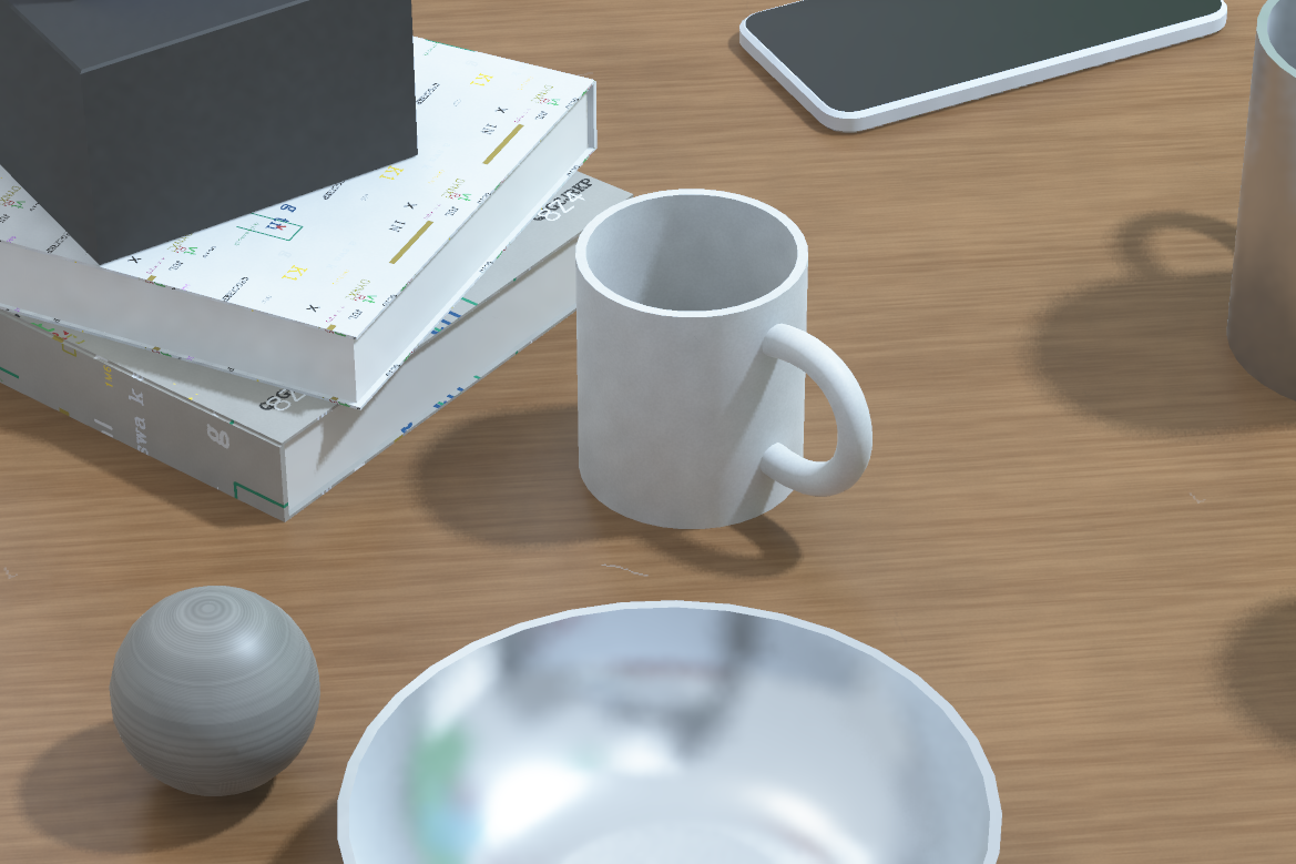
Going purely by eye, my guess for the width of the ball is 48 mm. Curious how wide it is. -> 55 mm
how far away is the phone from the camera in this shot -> 1386 mm
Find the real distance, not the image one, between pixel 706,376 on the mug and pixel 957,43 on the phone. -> 282 mm
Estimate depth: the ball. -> 1054 mm
